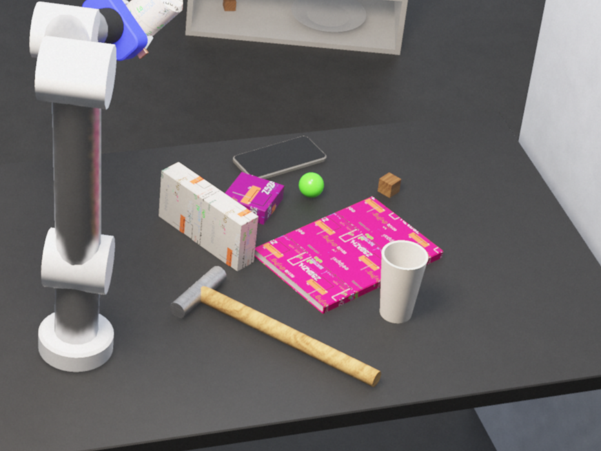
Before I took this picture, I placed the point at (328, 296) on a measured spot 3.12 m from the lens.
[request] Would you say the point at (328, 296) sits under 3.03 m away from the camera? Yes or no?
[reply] no
